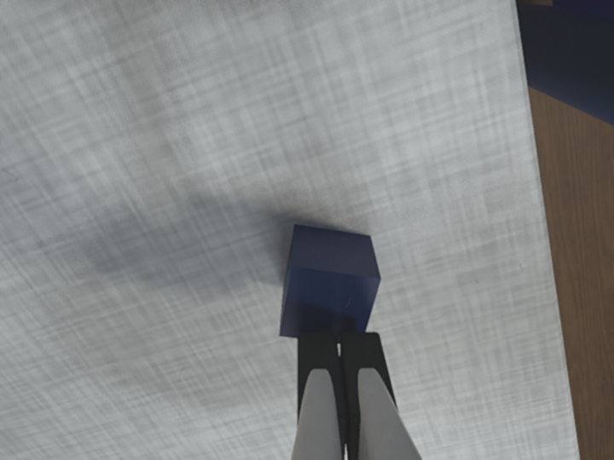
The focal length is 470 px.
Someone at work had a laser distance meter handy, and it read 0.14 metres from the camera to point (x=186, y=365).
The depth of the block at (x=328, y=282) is 0.1 metres.
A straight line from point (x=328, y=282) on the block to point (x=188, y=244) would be 0.04 metres long.
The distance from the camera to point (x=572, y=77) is 0.33 metres.
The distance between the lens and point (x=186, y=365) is 0.14 metres.
